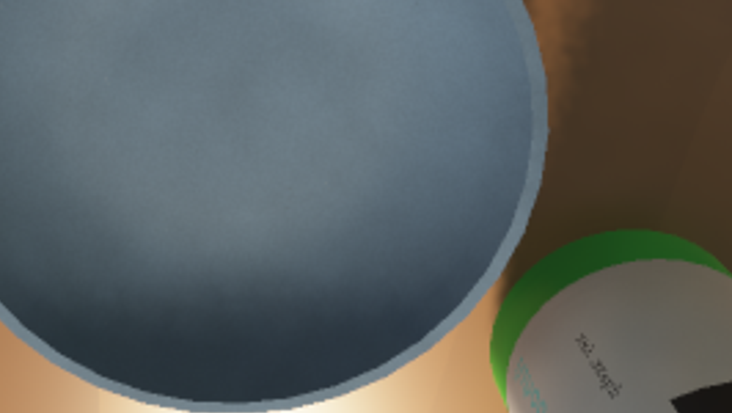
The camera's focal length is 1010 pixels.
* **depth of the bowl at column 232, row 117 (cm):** 22
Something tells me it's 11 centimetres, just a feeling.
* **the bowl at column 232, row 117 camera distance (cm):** 22
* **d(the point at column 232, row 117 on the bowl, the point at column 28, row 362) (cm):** 8
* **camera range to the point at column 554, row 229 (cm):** 25
